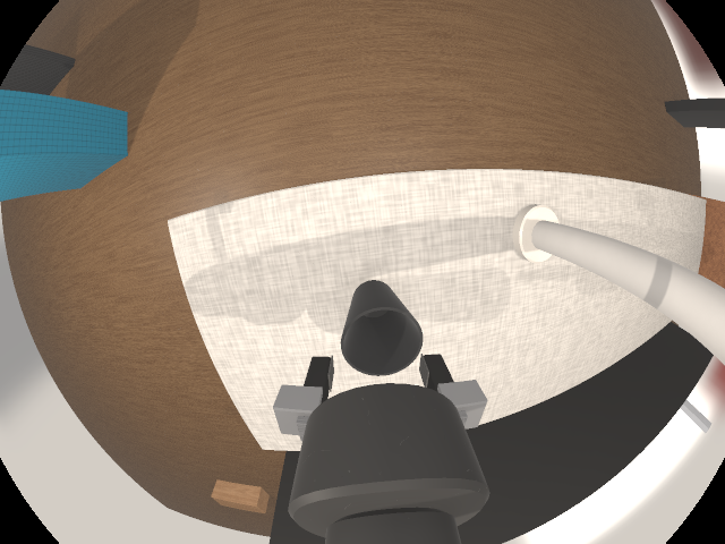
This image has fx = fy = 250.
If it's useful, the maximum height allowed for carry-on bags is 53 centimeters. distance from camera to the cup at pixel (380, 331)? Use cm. 32.2 cm.
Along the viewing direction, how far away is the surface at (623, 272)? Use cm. 14.7 cm.
